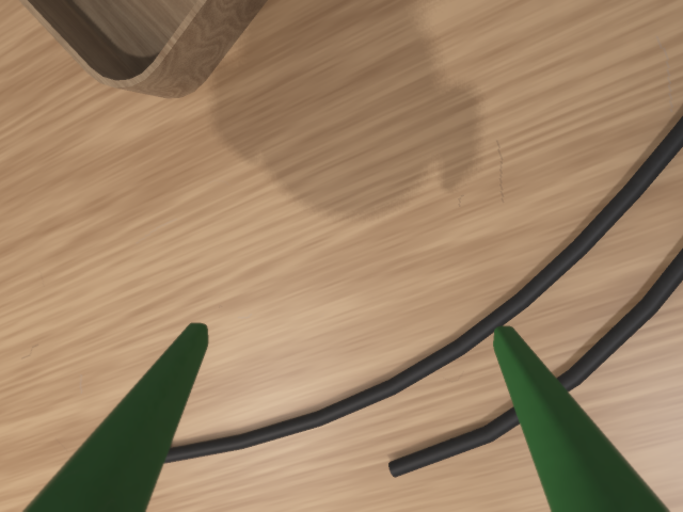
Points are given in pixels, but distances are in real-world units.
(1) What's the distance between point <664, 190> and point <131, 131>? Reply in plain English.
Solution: roughly 20.4 centimeters
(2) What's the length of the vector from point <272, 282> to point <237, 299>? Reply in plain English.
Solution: The distance is about 1.8 centimeters.
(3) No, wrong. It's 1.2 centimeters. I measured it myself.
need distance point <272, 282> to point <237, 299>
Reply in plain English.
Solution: It's 1.2 centimeters, as stated.
